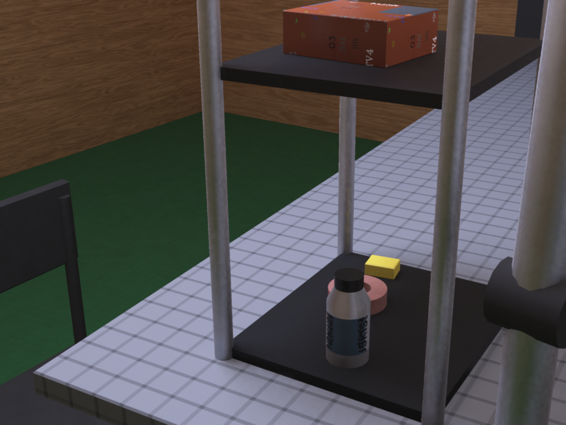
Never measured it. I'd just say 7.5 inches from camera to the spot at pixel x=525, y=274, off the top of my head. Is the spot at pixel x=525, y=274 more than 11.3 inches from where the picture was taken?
Yes
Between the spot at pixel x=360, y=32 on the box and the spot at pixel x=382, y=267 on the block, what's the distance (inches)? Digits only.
14.2
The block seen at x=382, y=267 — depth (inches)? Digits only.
39.5
